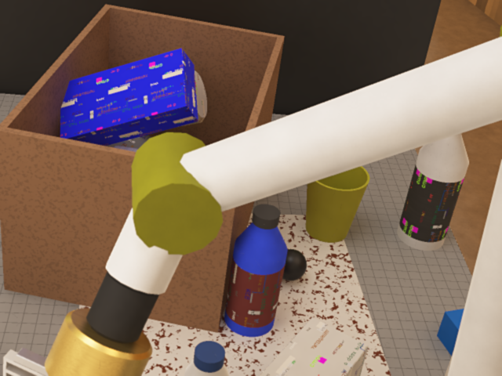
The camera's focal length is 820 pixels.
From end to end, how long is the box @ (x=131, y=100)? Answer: About 17.4cm.
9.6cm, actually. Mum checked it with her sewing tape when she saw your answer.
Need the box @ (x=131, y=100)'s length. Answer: 9.6cm.
